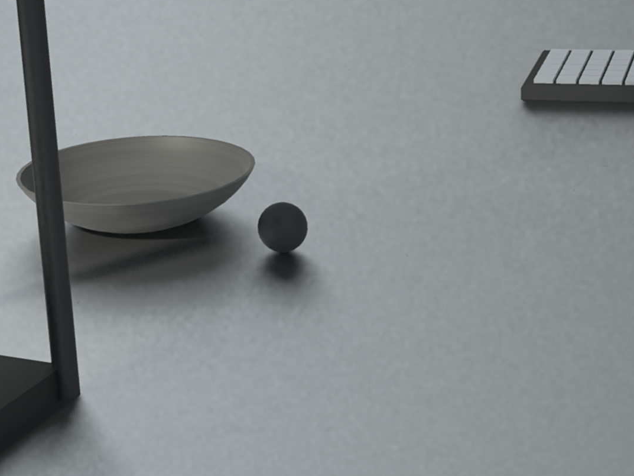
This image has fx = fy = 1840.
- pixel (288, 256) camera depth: 120 cm
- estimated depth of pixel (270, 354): 105 cm
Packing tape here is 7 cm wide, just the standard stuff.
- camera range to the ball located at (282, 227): 119 cm
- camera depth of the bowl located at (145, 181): 135 cm
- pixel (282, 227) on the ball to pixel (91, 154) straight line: 22 cm
